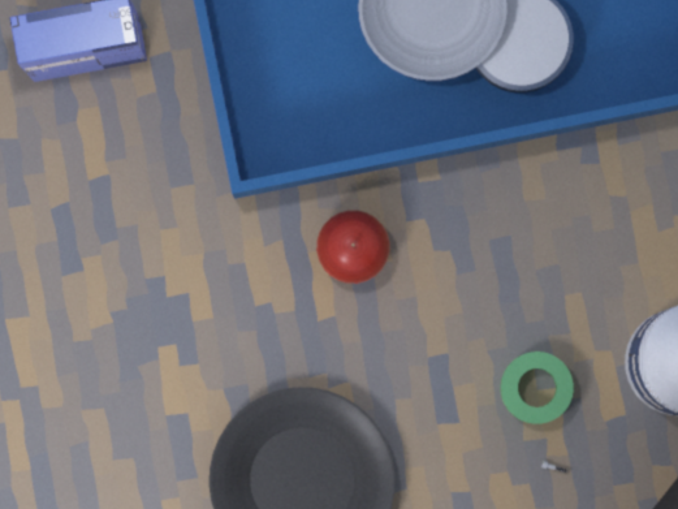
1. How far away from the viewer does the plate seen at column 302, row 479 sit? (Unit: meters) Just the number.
3.38
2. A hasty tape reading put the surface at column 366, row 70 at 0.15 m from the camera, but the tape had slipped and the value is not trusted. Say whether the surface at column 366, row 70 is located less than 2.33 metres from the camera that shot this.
No.
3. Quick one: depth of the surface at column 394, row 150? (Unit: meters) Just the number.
3.39
